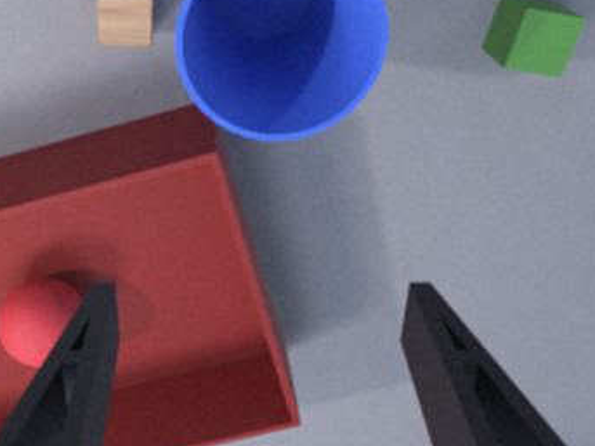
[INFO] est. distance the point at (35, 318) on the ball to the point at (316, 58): 22.5 cm.
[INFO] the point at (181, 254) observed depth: 46.7 cm.
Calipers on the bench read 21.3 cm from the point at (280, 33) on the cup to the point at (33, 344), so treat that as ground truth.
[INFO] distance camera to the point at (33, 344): 38.4 cm.
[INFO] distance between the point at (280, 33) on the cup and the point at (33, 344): 21.3 cm.
